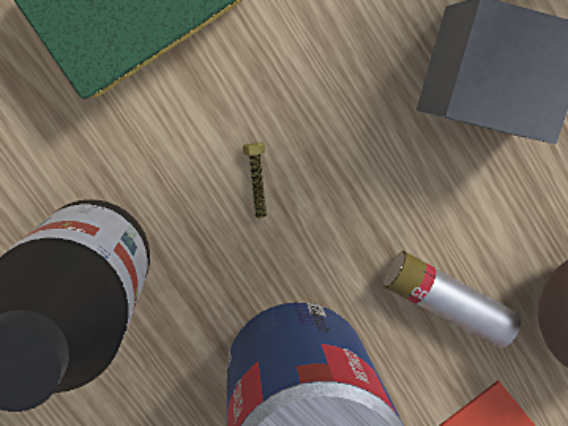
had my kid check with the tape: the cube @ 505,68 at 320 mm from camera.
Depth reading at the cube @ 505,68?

320 mm

